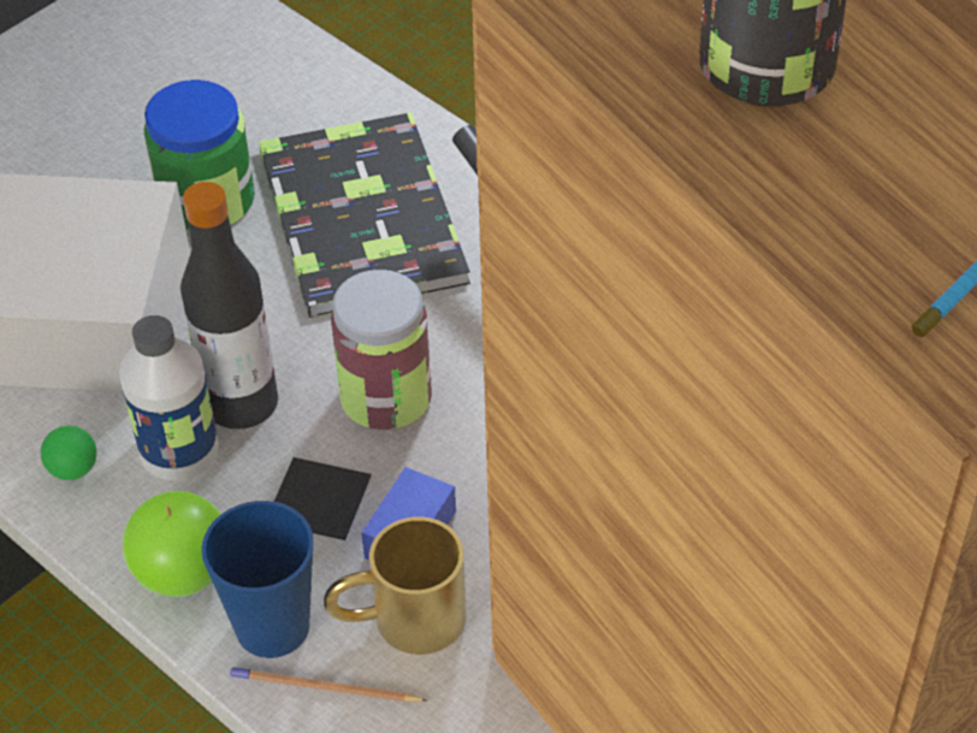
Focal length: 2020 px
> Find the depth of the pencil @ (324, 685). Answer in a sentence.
Seen from the camera, the pencil @ (324, 685) lies at a depth of 1.46 meters.
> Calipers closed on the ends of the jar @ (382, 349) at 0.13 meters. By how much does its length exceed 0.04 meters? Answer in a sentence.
It works out to 0.09 meters.
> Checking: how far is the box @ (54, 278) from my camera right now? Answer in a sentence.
The distance from the camera to the box @ (54, 278) is 1.59 meters.
